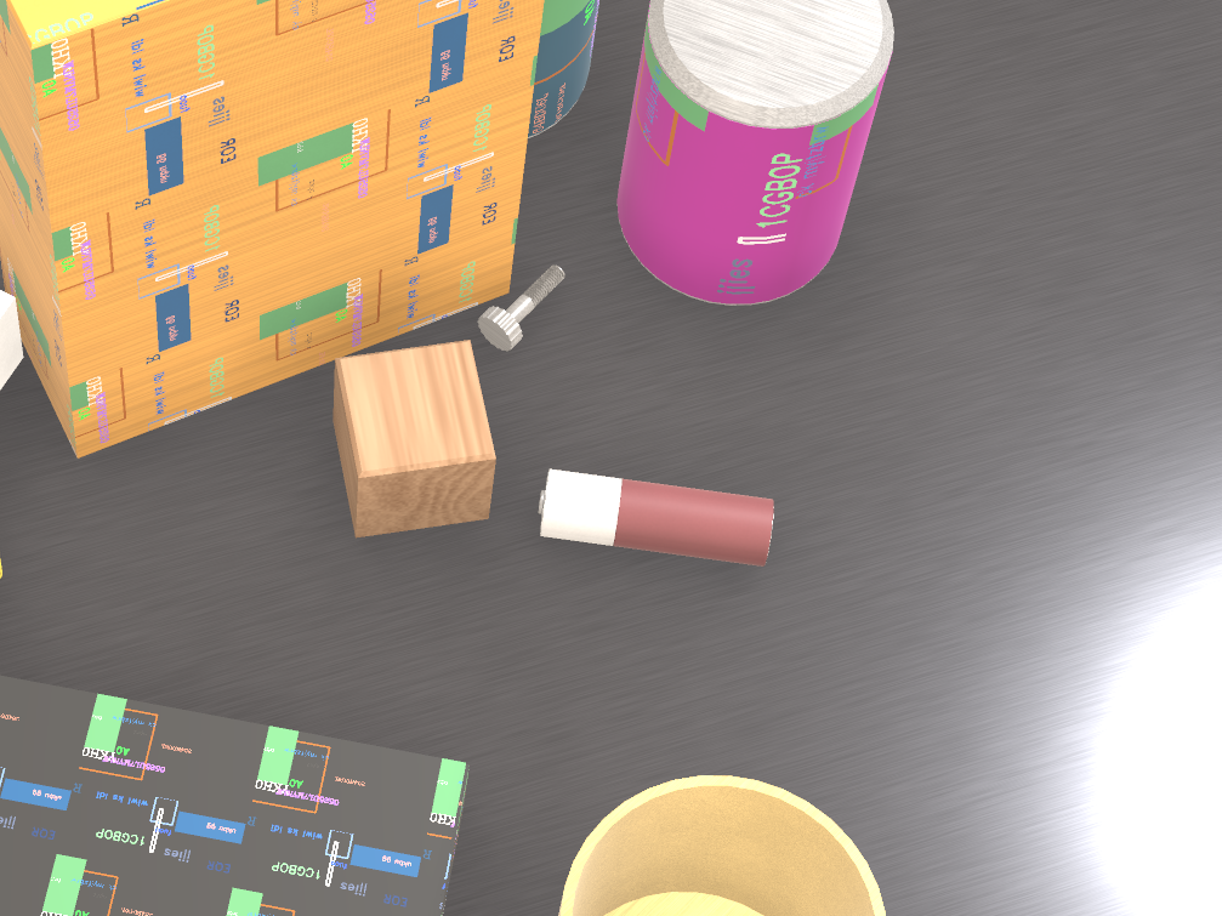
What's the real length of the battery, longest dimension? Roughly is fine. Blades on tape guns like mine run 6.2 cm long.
around 7 cm
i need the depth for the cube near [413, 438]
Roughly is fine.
around 97 cm
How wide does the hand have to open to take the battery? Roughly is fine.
around 2 cm
